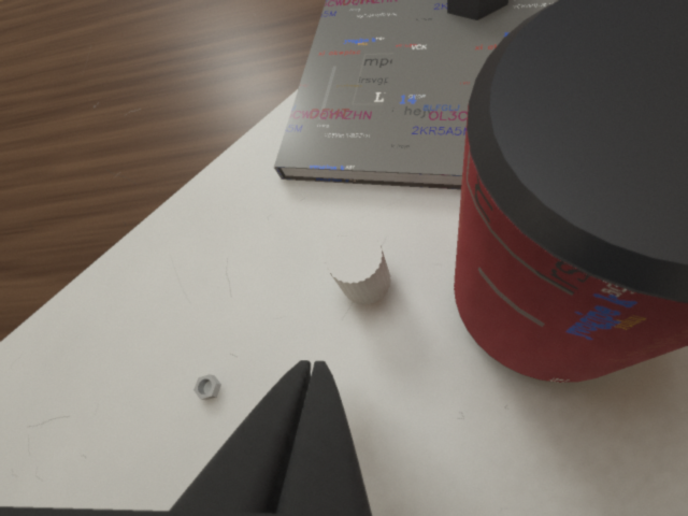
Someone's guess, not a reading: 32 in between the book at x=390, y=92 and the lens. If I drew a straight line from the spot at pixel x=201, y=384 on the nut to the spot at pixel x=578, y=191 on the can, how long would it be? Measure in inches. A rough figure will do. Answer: My estimate is 7 in.
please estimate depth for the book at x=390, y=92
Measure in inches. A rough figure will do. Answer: About 8 in.
